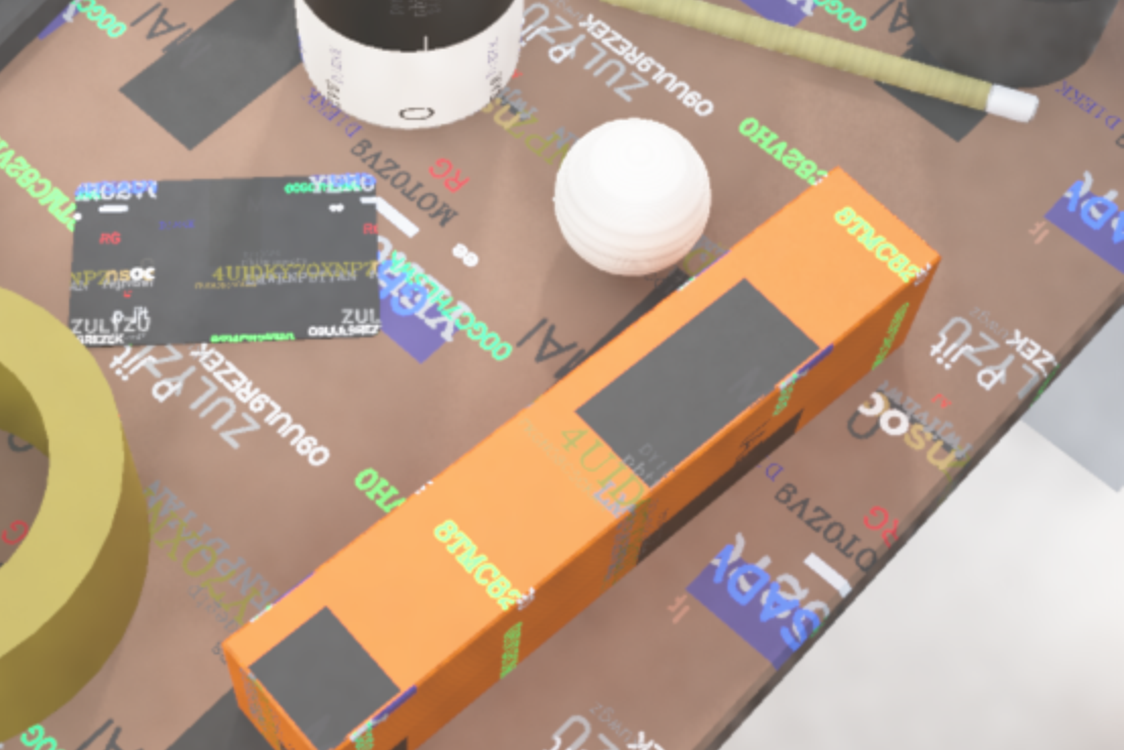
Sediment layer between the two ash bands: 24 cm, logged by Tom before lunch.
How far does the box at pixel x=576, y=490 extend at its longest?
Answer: 20.6 cm.
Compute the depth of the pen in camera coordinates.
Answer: 56.4 cm.
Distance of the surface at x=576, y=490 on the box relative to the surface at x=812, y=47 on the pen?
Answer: 18.6 cm.
